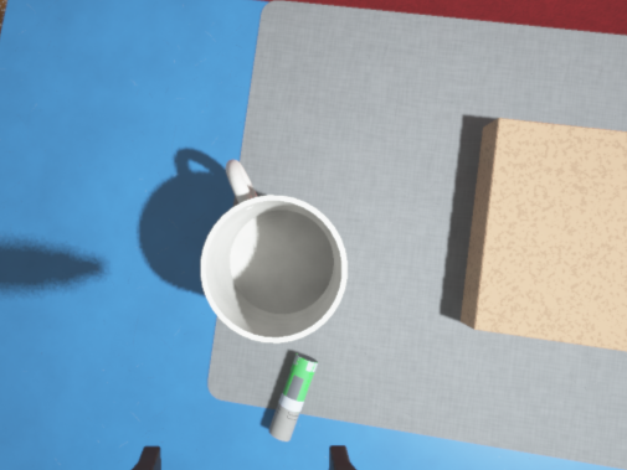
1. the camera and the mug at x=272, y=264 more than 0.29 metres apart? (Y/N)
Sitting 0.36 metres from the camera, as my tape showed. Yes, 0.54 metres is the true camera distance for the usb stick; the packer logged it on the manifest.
Y
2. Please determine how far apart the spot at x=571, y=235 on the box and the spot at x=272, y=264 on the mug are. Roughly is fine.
0.2 metres
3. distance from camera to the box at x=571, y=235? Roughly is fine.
0.34 metres
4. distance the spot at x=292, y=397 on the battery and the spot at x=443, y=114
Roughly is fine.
0.23 metres
